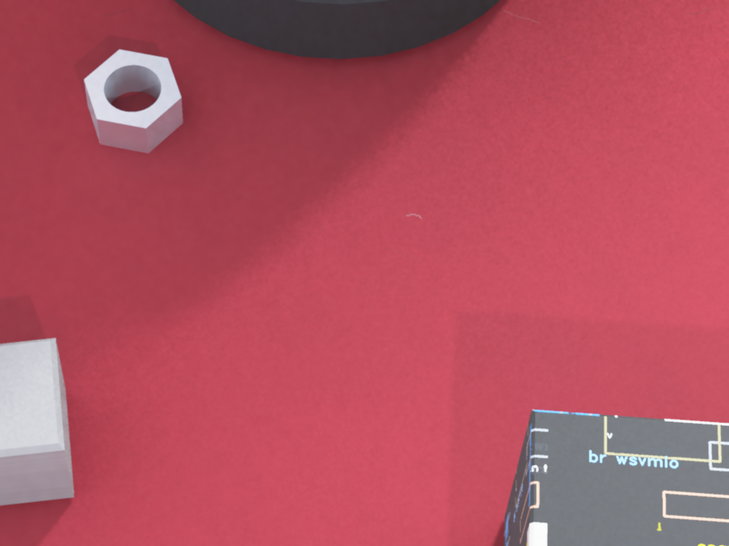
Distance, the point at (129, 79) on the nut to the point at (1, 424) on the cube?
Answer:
roughly 0.132 m
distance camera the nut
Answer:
roughly 0.608 m
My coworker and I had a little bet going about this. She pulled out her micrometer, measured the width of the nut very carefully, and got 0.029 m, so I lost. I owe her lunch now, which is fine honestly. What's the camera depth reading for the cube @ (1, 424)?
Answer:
roughly 0.568 m
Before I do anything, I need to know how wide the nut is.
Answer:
0.029 m
